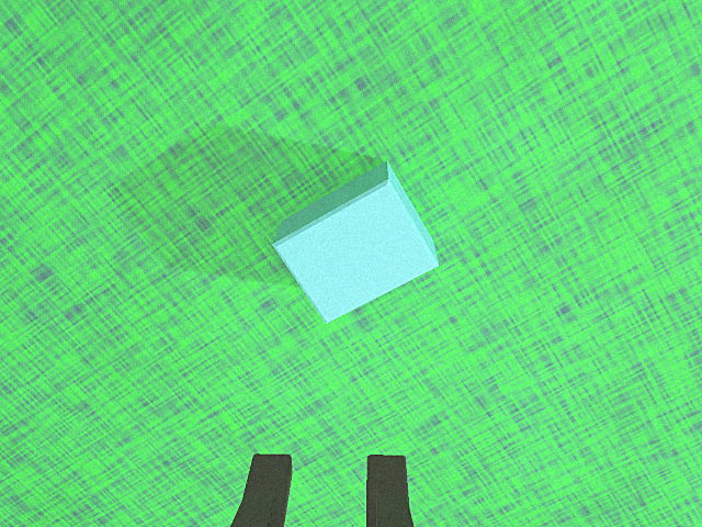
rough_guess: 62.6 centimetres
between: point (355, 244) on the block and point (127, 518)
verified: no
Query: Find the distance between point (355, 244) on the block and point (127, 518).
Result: approx 23 centimetres
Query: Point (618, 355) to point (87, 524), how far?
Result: It comes to 31 centimetres.
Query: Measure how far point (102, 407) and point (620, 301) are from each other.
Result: I'd say 26.9 centimetres.
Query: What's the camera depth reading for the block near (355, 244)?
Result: 25.5 centimetres.
